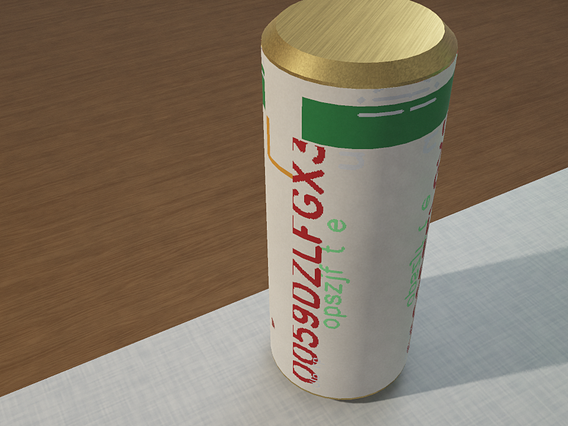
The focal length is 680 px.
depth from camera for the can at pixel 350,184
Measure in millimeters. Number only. 184
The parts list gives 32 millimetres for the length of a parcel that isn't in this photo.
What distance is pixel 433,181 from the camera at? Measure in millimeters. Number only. 200
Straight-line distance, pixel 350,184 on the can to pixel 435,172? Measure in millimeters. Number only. 31
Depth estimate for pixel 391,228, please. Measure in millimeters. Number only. 197
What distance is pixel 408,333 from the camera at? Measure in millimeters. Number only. 242
